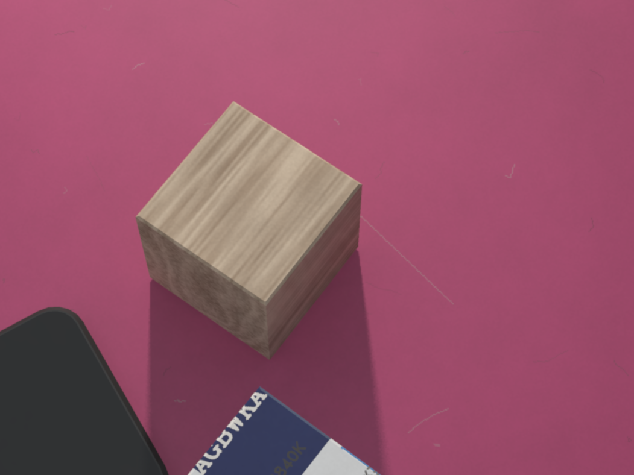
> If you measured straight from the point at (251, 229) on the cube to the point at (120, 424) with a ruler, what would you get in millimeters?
67 millimeters
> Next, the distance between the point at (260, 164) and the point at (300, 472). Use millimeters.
85 millimeters
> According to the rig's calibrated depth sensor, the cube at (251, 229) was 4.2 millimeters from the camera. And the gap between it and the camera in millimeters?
That 4.2 millimeters doesn't fit this picture. I'd estimate 432 millimeters.
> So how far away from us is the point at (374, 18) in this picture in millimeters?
508 millimeters
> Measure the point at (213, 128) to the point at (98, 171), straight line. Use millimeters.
58 millimeters
